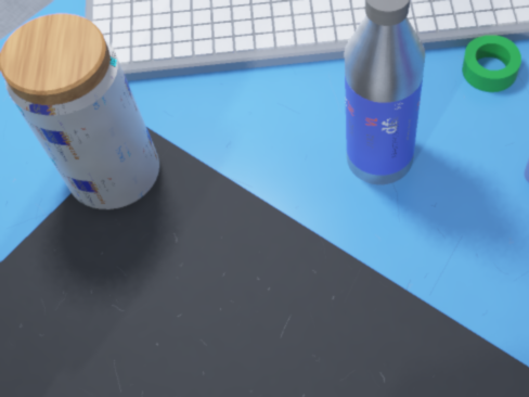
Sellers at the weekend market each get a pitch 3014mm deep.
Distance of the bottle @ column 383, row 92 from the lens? 535mm
